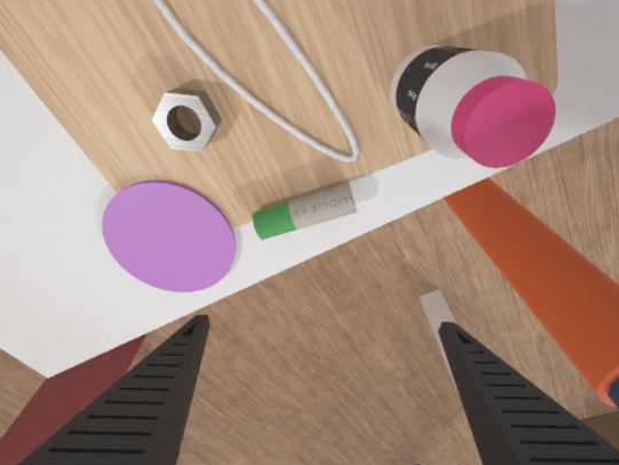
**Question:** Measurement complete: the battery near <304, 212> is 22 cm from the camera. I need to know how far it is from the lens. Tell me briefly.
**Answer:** From what you told me, 22 cm.

